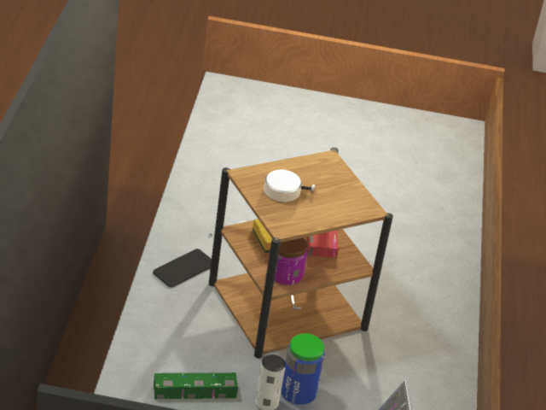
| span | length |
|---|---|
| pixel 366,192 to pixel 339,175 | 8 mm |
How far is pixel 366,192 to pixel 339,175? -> I think there's been a mix-up: it looks like 8 cm, not 8 mm.
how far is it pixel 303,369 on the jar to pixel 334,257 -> 33 cm.
